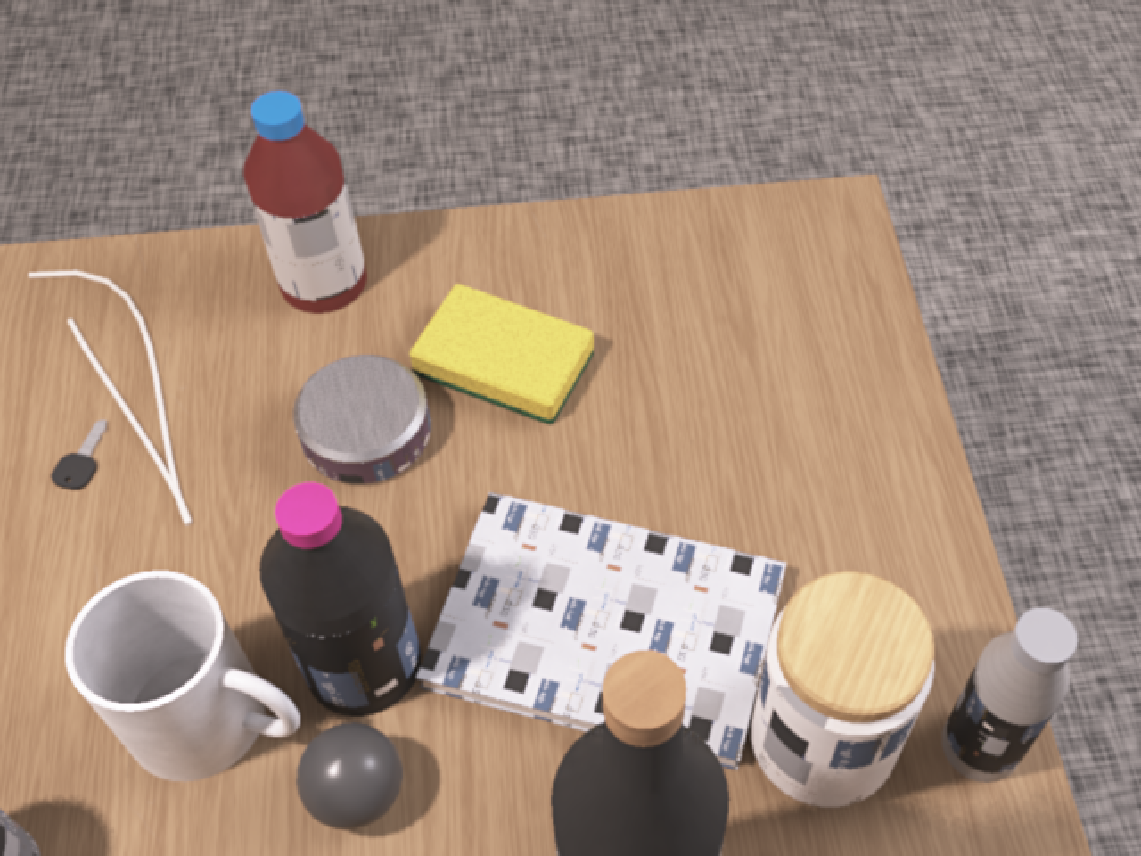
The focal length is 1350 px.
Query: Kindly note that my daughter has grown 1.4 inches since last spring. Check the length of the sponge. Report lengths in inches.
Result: 4.3 inches
